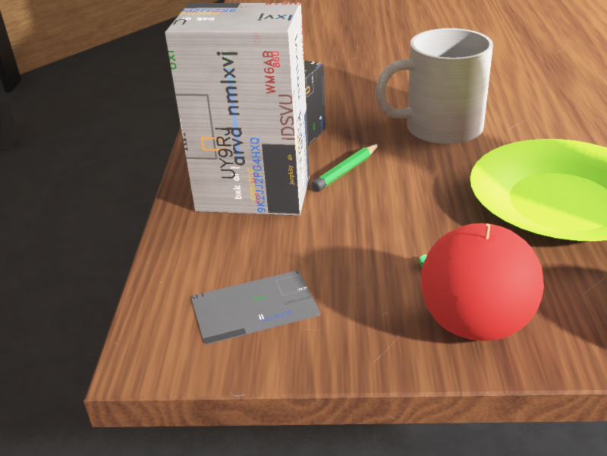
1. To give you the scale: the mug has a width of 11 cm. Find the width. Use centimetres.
11
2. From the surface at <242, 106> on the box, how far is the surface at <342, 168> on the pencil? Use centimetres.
14
